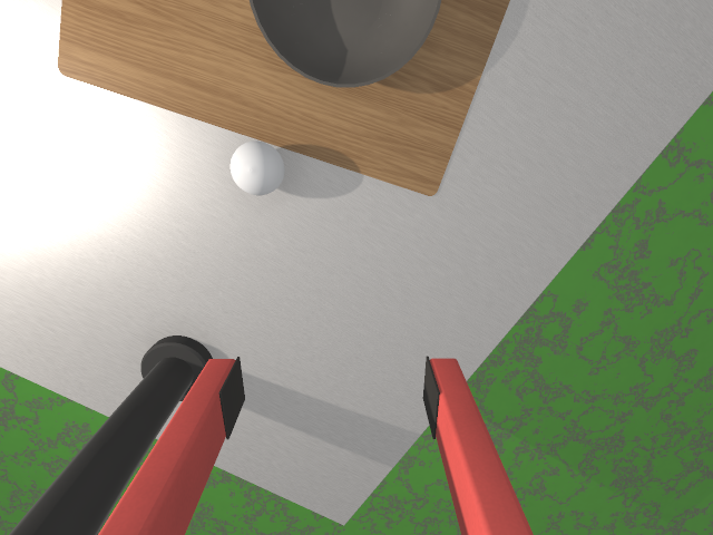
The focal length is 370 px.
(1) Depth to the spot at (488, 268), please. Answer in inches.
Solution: 18.3 inches
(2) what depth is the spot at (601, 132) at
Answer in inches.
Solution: 16.4 inches
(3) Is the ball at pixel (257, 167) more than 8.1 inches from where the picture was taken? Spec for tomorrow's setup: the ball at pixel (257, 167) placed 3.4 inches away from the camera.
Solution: yes
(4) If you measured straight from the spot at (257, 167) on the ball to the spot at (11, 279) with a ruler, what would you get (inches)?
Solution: 14.5 inches
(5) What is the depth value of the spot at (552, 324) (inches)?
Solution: 59.4 inches
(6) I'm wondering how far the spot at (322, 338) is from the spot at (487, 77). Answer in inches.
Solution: 14.5 inches
